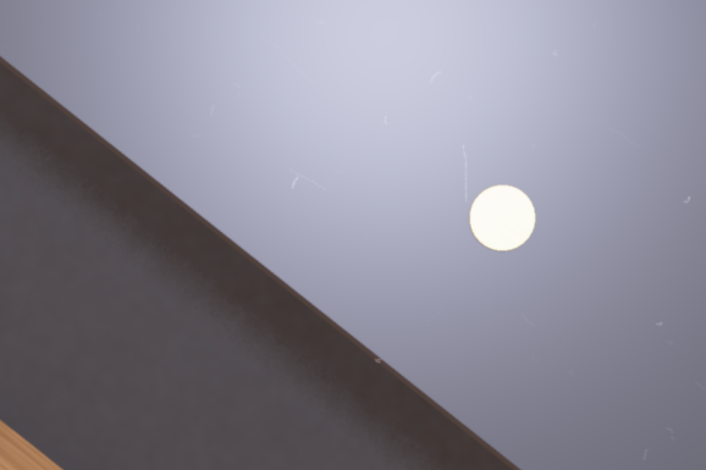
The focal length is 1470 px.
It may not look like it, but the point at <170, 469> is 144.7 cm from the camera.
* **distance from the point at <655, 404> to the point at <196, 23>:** 24.7 cm
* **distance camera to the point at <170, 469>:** 144.7 cm
